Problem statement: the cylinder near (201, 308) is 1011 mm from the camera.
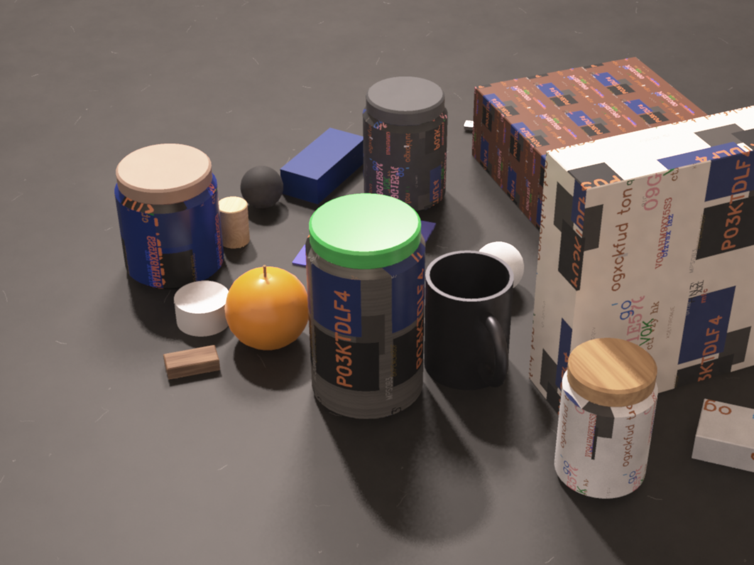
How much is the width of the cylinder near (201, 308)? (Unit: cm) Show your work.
Depth = 101.1 cm (given)
Opposite edges: (175, 309), (224, 308)
Size in pixels = √((224 - 175)² + (309 - 308)²) = 49 px
Focal length ≈ 1290 px
Physical size = depth · size in pixels / focal length = 101.1 · 49 / 1290 = 3.8 cm
